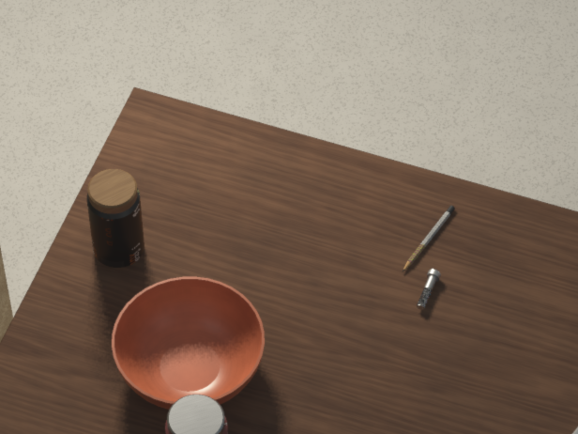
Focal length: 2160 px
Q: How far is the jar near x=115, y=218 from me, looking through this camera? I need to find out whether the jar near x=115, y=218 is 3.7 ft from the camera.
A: I'd estimate 8.1 ft.
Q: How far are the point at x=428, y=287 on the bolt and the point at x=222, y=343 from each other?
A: It comes to 0.8 ft.
